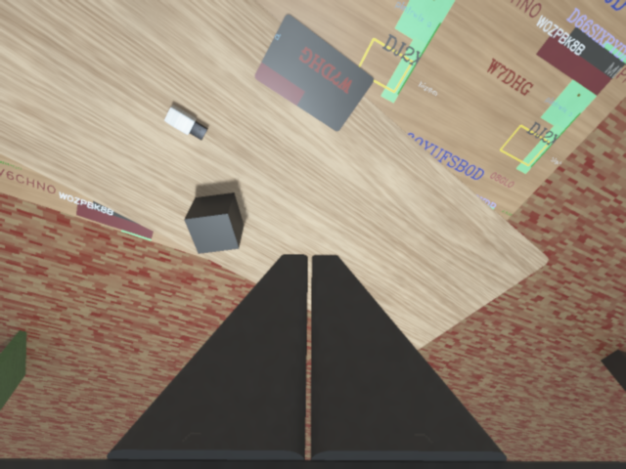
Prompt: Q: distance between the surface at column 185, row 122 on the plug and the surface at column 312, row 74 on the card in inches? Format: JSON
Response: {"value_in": 4.5}

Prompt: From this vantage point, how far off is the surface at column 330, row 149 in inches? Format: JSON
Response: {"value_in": 12.7}

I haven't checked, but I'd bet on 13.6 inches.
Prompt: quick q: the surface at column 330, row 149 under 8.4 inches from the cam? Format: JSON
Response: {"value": false}

